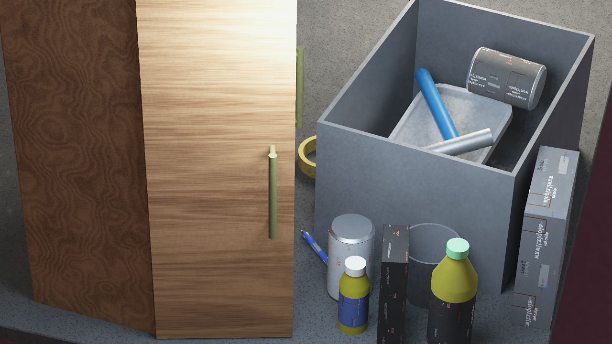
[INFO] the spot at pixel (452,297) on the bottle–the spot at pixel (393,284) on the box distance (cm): 8
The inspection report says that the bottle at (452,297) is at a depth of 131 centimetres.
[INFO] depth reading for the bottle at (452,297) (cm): 131
